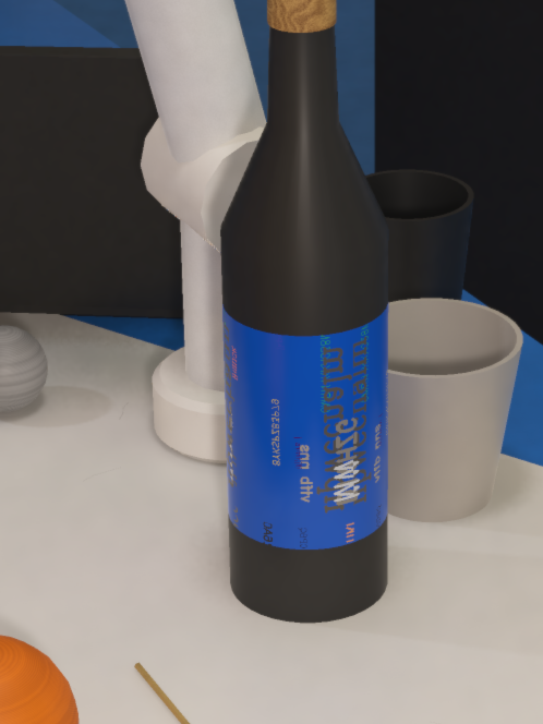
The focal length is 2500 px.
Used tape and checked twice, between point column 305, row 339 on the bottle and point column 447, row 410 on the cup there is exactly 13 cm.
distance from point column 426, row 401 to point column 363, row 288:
12 cm.
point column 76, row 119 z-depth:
133 cm.
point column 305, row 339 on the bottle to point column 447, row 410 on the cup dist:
13 cm.
